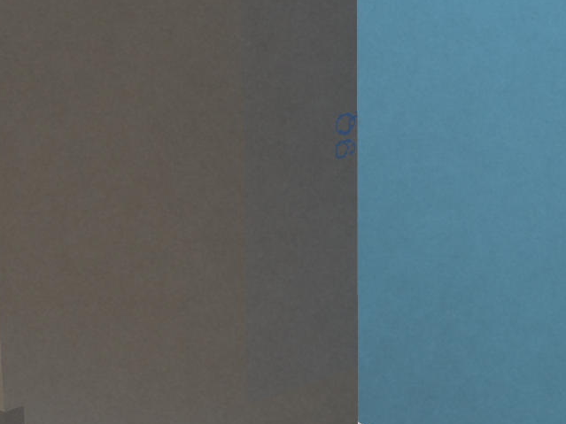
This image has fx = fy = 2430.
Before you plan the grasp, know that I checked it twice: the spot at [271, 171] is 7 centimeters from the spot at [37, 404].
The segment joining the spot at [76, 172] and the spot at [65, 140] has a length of 0.7 centimeters.
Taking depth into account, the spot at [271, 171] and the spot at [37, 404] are 7 centimeters apart.
